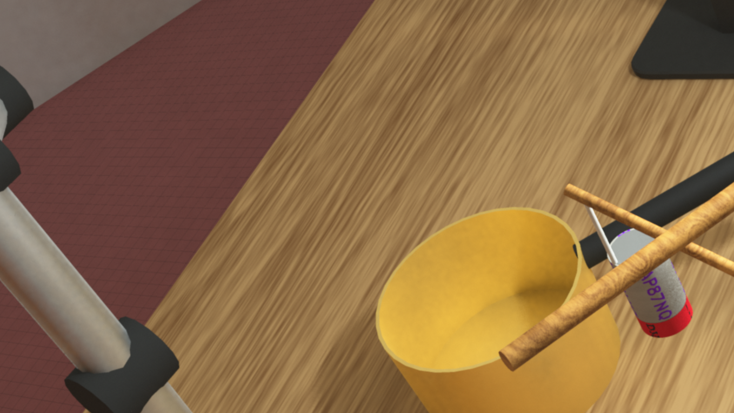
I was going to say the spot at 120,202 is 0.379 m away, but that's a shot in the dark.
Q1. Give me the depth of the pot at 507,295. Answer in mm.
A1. 1205 mm

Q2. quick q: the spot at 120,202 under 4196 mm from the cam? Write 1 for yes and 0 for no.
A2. 1

